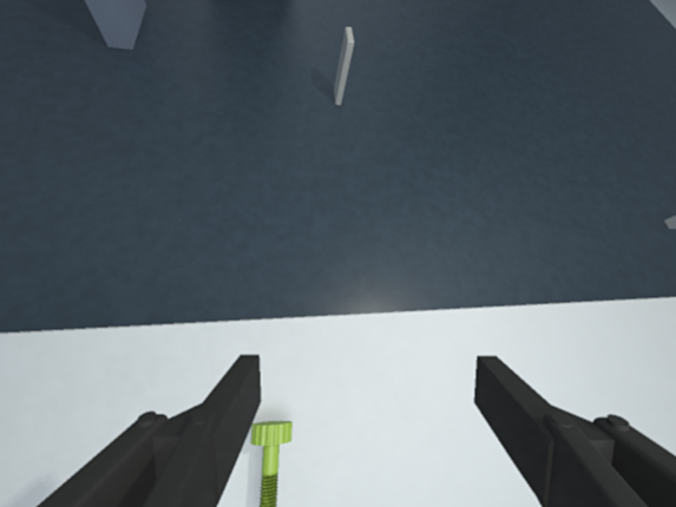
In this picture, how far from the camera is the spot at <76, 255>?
About 50 inches
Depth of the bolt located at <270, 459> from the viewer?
About 13.8 inches
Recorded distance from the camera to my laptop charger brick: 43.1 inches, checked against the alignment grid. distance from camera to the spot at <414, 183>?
About 68.8 inches
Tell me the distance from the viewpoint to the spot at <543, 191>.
About 75 inches
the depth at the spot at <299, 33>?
About 83.5 inches
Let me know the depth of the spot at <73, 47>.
About 67.3 inches
